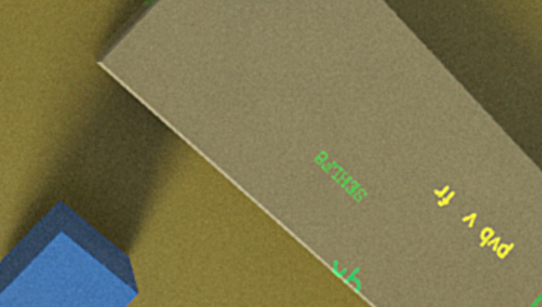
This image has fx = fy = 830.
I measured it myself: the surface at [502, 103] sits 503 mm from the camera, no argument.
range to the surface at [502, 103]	503 mm
